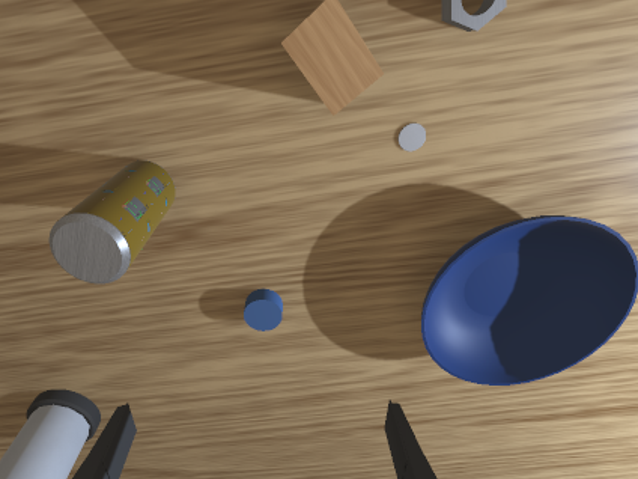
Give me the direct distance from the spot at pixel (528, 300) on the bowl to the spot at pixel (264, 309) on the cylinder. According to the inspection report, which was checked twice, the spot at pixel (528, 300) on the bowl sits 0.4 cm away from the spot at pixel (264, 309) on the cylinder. That 0.4 cm doesn't fit this picture. I'd estimate 29 cm.
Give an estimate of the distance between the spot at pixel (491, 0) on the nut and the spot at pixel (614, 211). 24 cm
